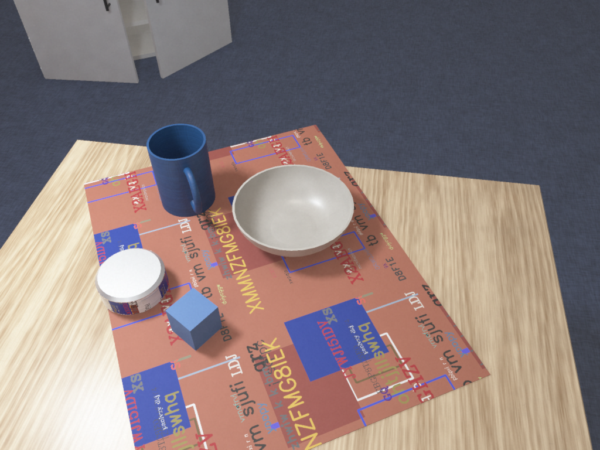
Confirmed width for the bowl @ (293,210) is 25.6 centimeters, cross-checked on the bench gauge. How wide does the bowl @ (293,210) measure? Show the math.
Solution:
Physical size = 25.6 cm (your figure)
Answer: 25.6 cm
